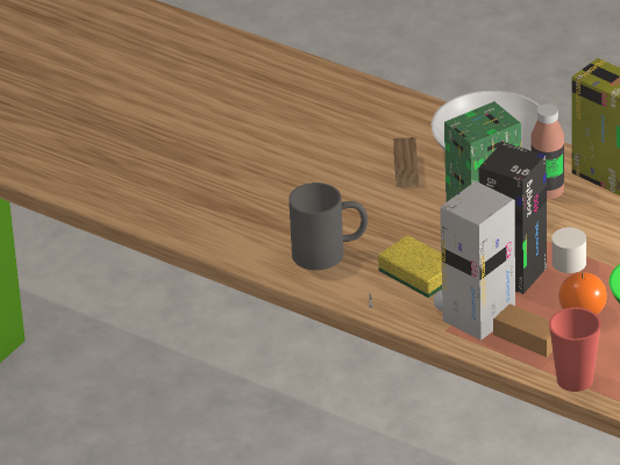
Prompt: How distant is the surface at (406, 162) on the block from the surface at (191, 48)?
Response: 0.49 meters.

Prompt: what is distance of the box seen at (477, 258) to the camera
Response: 5.08 meters.

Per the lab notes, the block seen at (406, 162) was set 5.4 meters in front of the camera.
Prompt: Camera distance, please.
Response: 5.4 meters.

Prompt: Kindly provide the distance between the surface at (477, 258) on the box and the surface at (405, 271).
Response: 0.2 meters.

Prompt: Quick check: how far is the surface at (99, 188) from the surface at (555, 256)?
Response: 0.69 meters.

